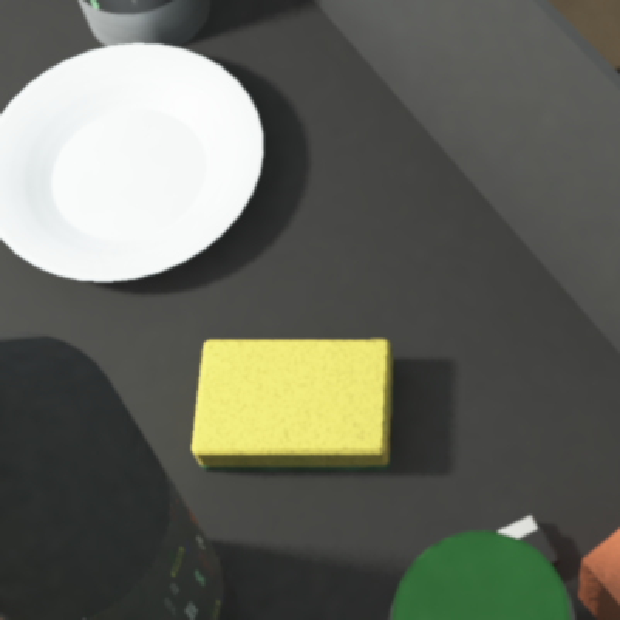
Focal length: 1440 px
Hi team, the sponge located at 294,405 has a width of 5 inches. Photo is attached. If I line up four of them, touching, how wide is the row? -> 20 inches
